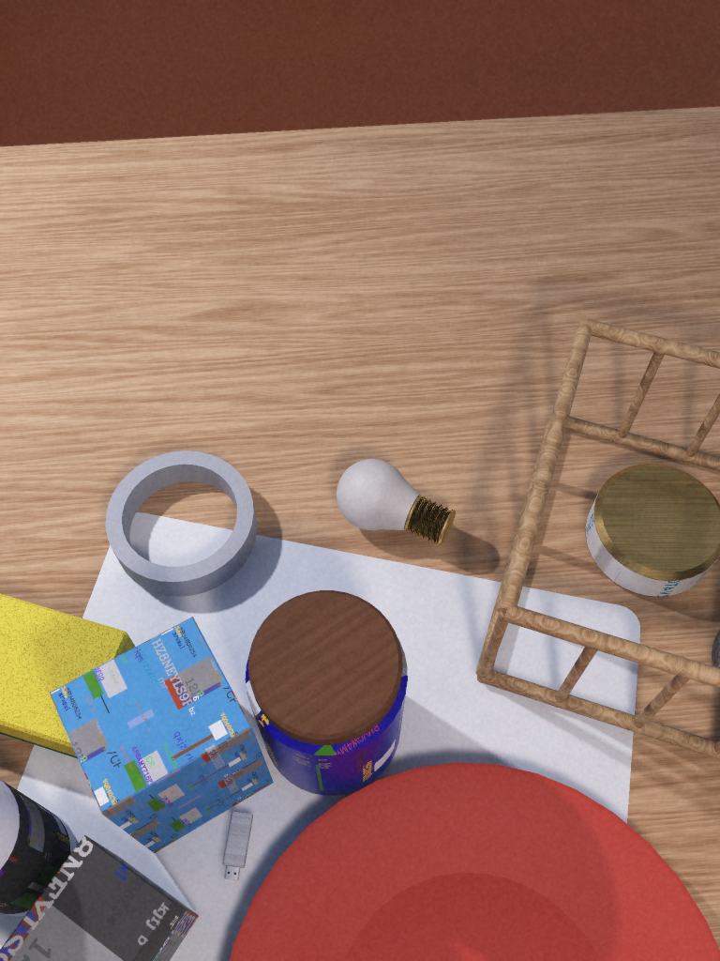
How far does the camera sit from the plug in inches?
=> 21 in
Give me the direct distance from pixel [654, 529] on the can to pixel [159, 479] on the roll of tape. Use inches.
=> 13 in
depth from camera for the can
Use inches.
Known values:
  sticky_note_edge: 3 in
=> 23.6 in
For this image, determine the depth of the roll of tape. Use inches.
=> 25.4 in
